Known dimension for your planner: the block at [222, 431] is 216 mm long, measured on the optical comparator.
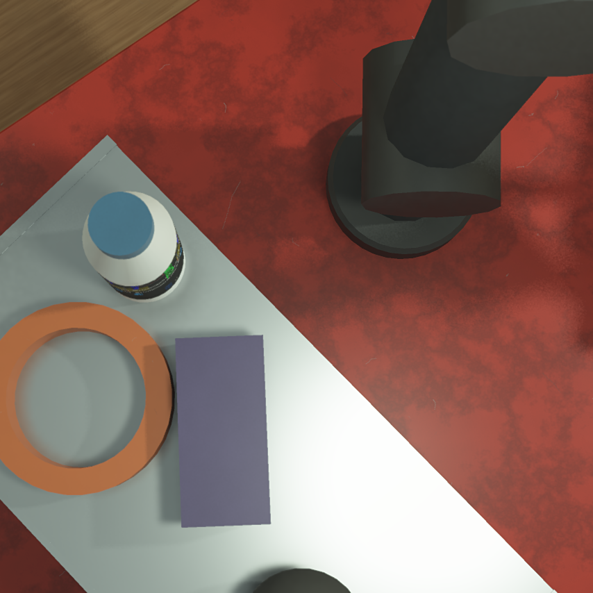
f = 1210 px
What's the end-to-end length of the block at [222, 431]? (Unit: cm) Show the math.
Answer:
Real span = 21.6 cm, as given
There's nothing to calculate: the length is 21.6 cm.
